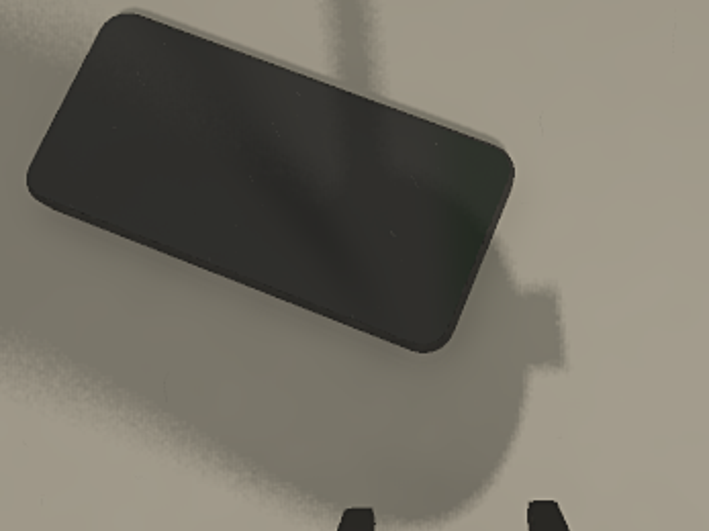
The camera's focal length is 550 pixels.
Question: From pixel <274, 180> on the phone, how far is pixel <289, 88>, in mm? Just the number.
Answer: 34

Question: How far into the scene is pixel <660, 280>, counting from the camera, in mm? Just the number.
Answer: 178

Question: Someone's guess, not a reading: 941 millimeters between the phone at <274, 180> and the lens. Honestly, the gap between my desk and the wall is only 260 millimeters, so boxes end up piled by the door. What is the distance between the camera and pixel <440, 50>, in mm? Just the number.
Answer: 220

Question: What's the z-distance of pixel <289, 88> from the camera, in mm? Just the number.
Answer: 216

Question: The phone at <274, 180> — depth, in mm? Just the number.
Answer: 206

